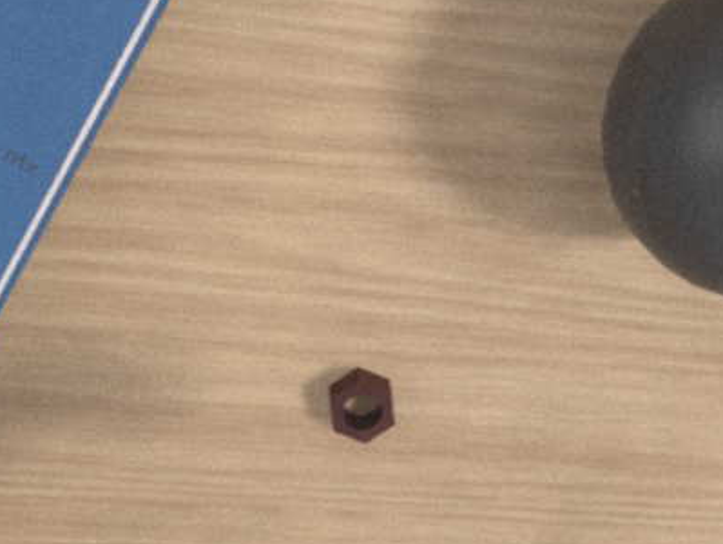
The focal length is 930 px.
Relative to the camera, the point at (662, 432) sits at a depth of 204 mm.
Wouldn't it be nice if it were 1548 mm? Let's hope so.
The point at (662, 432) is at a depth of 204 mm.
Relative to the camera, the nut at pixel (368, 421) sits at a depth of 196 mm.
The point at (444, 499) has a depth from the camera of 207 mm.
